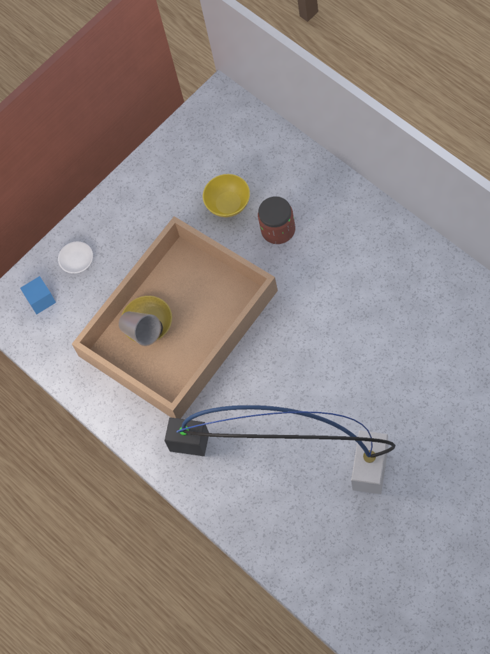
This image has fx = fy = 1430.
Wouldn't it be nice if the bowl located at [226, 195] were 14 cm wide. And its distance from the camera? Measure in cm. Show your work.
Physical size ≈ 11.3 cm
Edges: (203, 195), (249, 195)
Size in the image = 249 − 203 = 46 px
Distance = focal length × physical size / size in the image = 1430 × 11.3 / 46 = 351.3 cm
